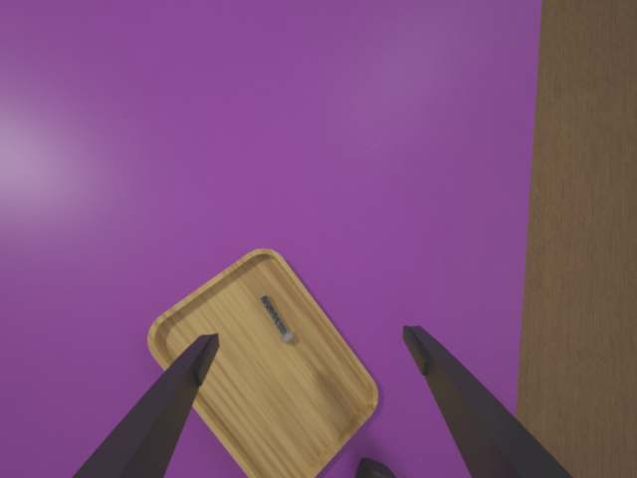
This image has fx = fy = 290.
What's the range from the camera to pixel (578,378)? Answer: 1.239 metres.
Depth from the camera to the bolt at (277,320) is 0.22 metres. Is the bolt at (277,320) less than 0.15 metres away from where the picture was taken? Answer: No.
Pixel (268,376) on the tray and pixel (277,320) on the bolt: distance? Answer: 0.043 metres.
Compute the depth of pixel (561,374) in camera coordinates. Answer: 1.232 metres.
